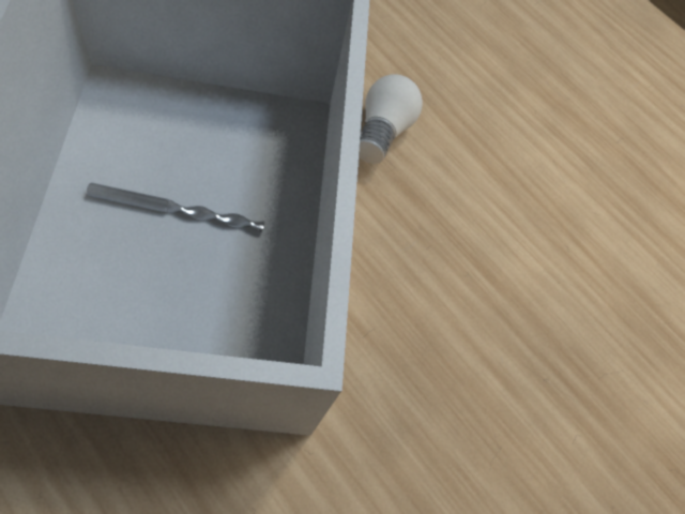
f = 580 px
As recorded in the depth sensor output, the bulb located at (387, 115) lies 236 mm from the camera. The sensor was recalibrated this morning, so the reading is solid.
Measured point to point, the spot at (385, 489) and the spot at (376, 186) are 119 mm apart.
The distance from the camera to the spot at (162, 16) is 219 mm.
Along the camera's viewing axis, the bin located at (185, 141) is 235 mm out.
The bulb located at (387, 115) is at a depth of 236 mm.
